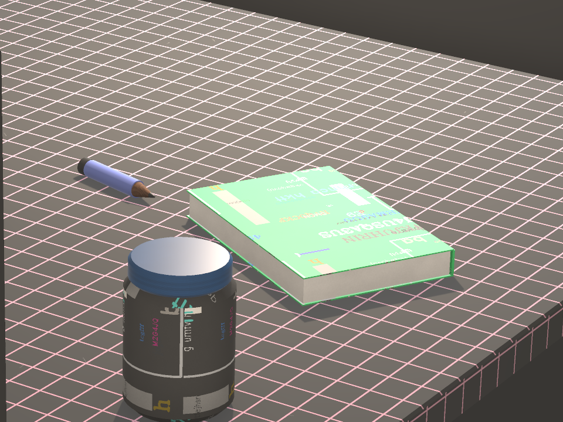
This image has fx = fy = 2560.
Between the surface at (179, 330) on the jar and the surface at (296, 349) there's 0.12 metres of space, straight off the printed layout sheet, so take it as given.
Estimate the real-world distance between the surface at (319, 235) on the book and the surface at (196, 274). Roughly 0.22 metres
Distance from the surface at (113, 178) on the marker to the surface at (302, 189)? Roughly 0.11 metres
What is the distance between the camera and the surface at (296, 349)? Roughly 1.31 metres
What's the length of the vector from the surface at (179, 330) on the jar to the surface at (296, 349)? 0.12 metres
